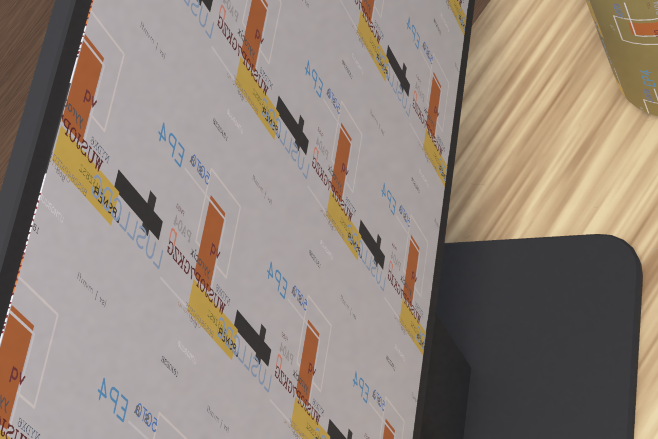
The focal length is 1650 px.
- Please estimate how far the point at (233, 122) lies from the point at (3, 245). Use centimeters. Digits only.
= 16.2
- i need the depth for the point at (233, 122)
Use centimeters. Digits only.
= 61.9
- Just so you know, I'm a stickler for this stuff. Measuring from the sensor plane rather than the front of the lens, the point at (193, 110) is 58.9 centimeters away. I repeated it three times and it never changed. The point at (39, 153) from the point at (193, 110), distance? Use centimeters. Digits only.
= 10.4
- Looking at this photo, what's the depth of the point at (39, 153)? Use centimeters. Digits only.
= 49.4
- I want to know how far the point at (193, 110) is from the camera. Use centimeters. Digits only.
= 58.9
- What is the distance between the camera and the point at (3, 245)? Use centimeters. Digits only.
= 47.4
